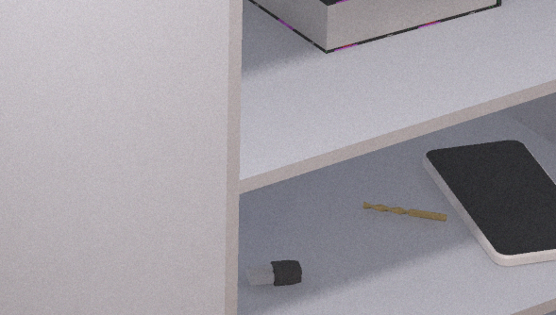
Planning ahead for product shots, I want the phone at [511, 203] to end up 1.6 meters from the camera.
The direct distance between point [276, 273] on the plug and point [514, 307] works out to 0.15 meters.
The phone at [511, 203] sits 2.18 meters from the camera.
